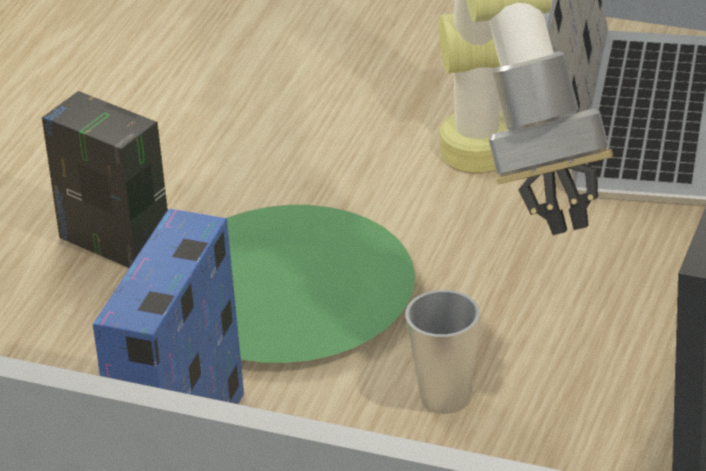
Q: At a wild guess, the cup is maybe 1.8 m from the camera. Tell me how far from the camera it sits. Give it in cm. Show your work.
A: True size ≈ 5.8 cm
Opposite edges: (412, 352), (475, 352)
Apparent size = 475 − 412 = 63 px
Focal length ≈ 2560 px
Depth = focal length × true size ÷ apparent size = 2560 × 5.8 ÷ 63 = 235.7 cm
